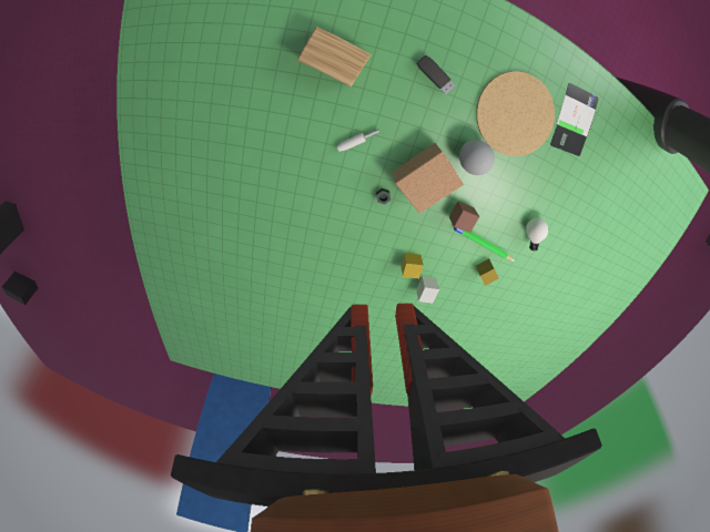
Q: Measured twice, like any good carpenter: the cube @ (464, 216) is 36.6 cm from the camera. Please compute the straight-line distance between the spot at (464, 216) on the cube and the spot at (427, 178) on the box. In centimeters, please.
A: Approx. 7.9 cm.
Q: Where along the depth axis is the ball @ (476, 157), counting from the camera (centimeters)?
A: Approx. 30.2 cm.
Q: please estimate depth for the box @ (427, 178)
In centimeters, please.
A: Approx. 32.6 cm.
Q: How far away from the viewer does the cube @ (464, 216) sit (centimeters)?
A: 36.6 cm.
